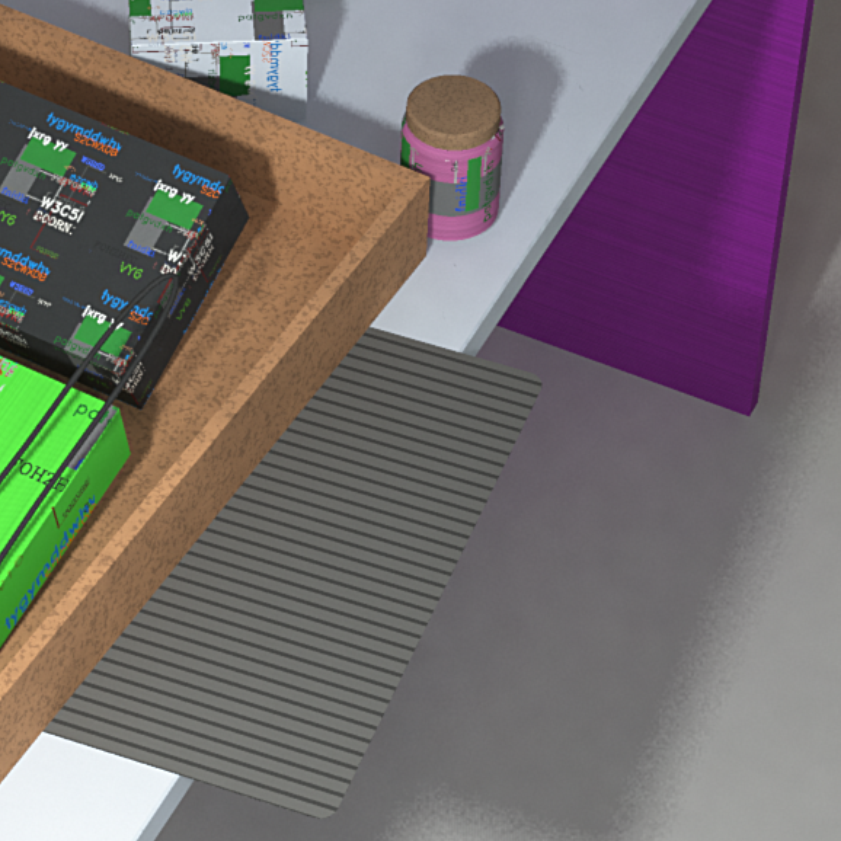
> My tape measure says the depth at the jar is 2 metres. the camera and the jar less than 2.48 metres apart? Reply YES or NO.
YES.
